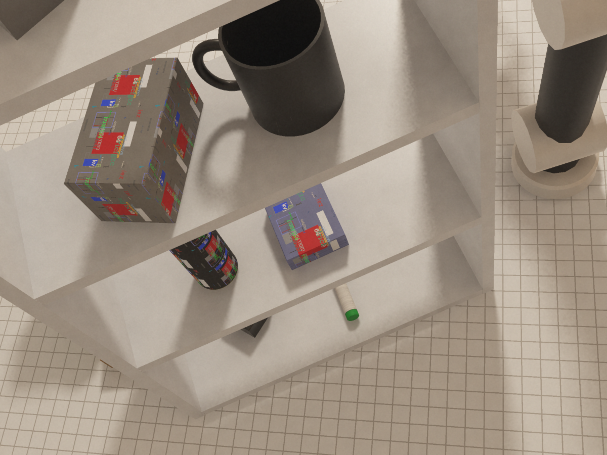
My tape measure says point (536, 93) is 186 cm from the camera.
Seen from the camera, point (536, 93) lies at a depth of 186 cm.
